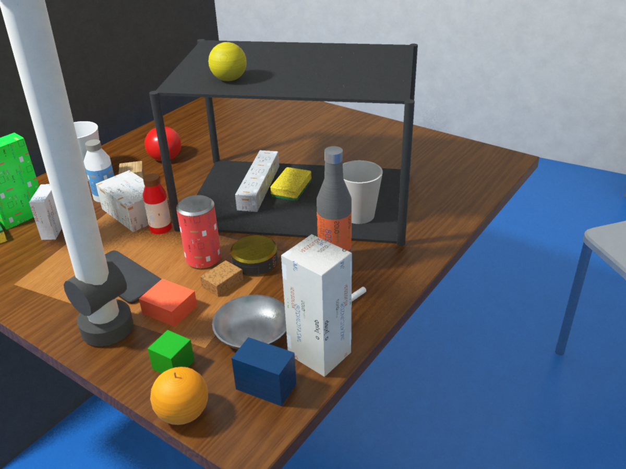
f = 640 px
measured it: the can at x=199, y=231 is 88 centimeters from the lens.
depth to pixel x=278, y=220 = 100.9 centimeters
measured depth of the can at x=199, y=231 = 88 centimeters
